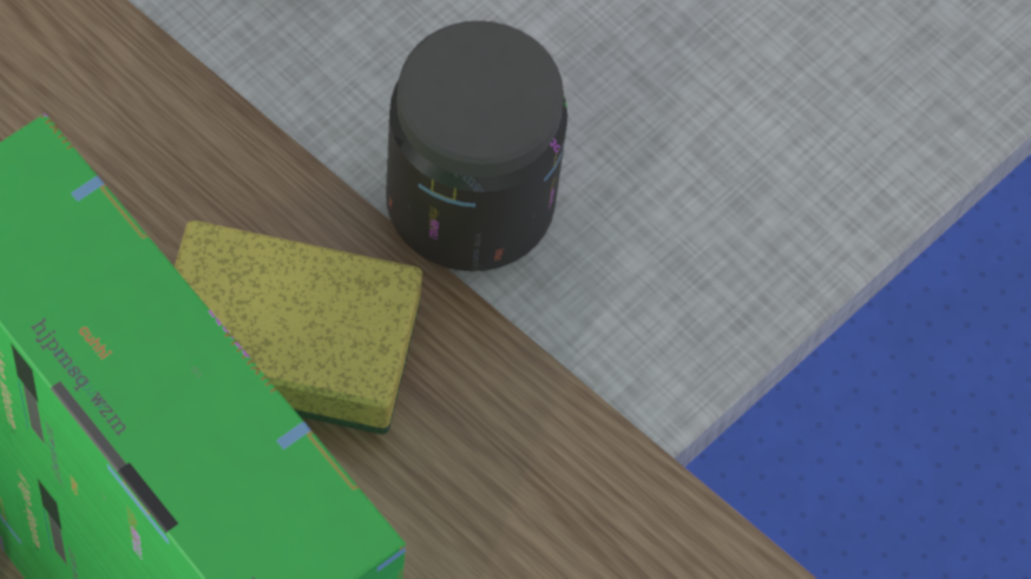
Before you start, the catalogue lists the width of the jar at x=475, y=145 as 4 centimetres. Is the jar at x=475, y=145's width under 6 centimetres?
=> yes
